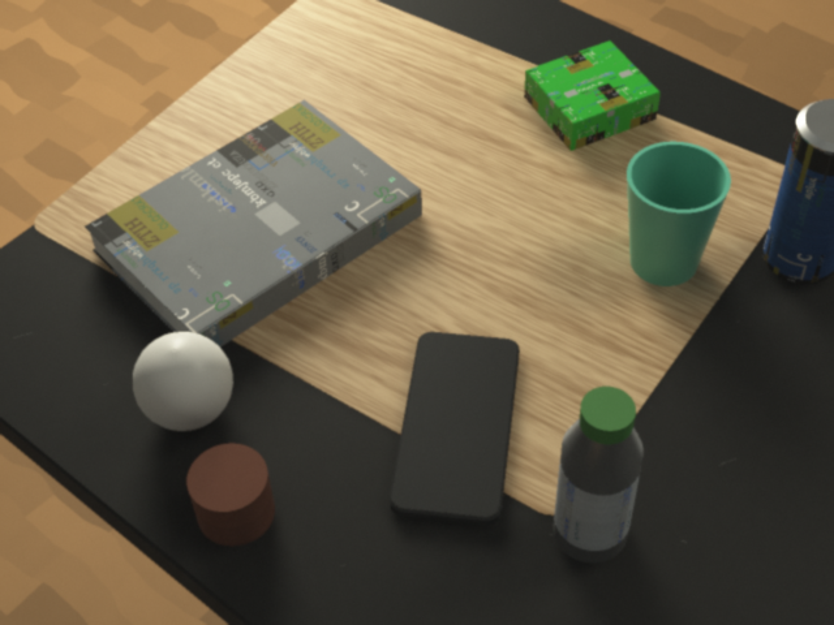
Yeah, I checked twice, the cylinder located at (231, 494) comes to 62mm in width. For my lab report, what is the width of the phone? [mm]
92mm.

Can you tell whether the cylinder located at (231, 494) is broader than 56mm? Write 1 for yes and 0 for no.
1

